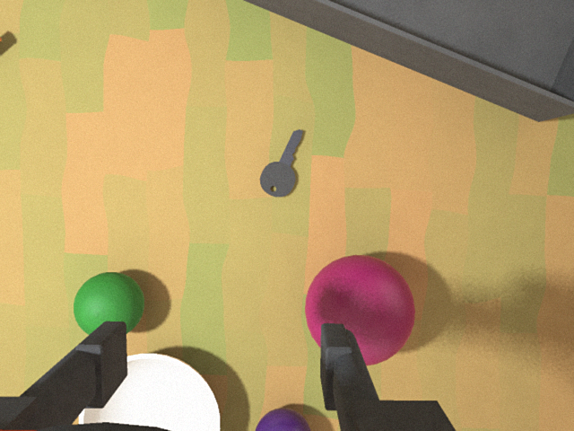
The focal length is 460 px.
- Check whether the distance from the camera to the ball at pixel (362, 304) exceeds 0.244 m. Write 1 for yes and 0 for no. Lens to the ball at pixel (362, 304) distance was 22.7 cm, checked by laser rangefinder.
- 0
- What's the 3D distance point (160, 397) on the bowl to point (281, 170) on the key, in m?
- Straight line: 0.159 m.
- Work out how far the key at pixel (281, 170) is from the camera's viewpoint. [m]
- The camera is 0.277 m from the key at pixel (281, 170).
